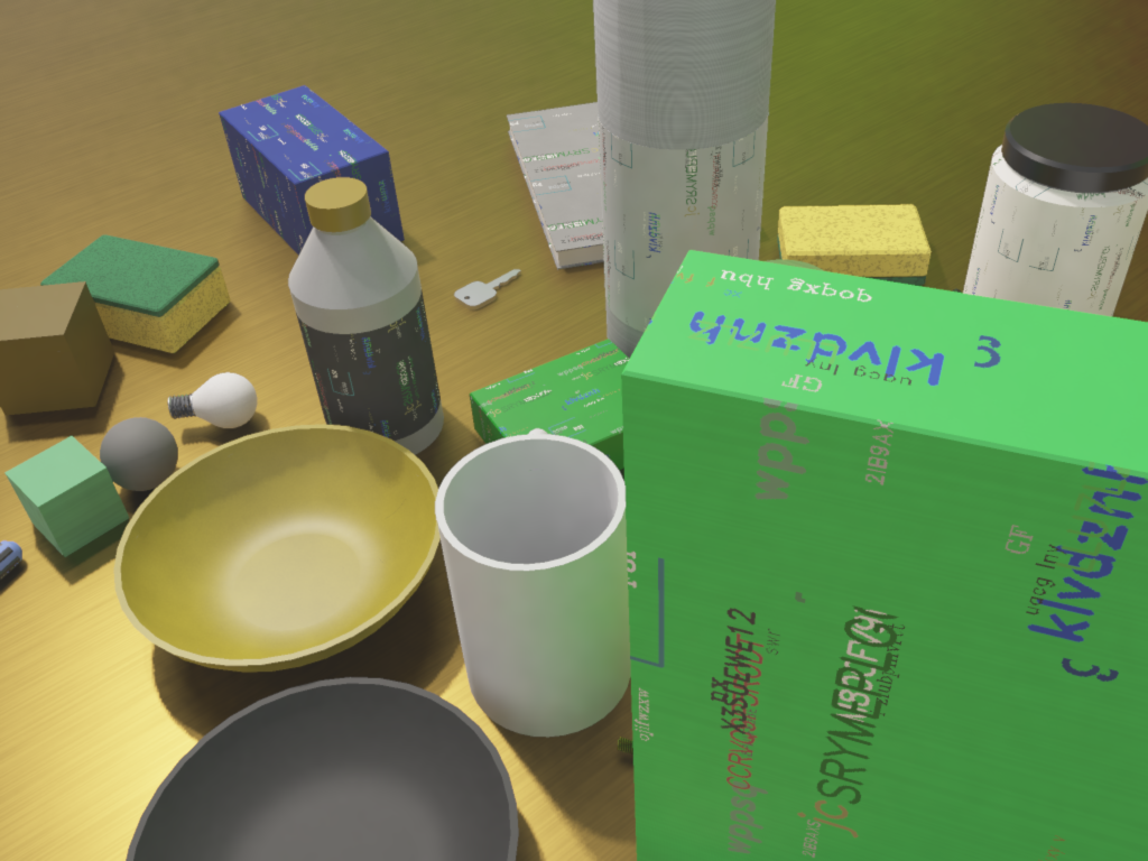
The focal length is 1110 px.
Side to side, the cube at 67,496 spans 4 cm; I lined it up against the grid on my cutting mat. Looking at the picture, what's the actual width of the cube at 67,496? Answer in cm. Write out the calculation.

Actual size = 4.0 cm (from the question)
So the width is 4.0 cm.
